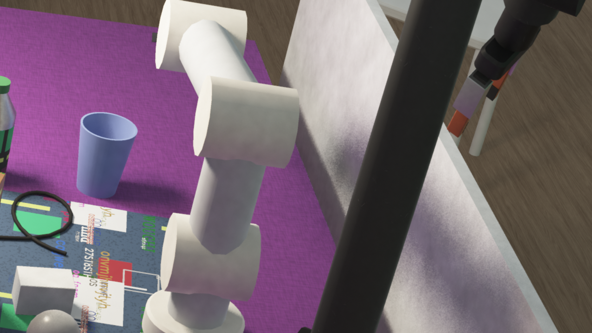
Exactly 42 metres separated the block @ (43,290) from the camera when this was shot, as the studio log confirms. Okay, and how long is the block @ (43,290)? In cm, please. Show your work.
42 metres can't be right, so I'll go by the picture.
Depth ≈ 228.7 cm
Edges: (12, 289), (74, 293)
Size in the image = sqrt((74 - 12)^2 + (293 - 289)^2) = 62 px
Focal length ≈ 1800 px
Real size = depth * size in the image / focal length = 228.7 * 62 / 1800 = 7.9 cm
